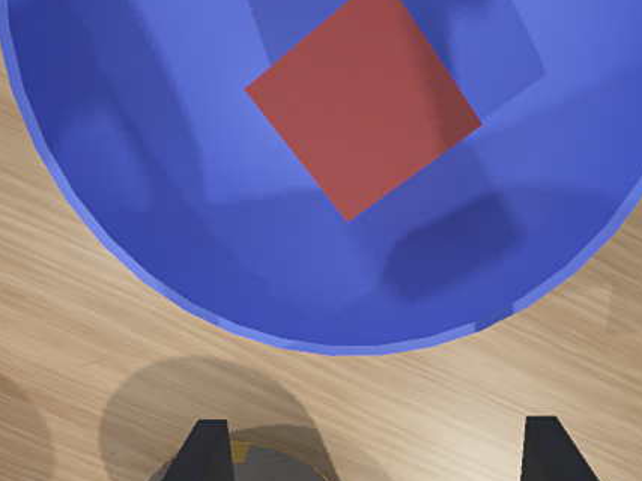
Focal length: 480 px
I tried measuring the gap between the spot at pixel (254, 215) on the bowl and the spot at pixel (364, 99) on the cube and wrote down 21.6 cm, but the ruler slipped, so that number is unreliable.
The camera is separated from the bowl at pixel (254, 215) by 14.4 cm.
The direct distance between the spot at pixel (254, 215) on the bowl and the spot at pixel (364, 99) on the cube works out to 5.6 cm.
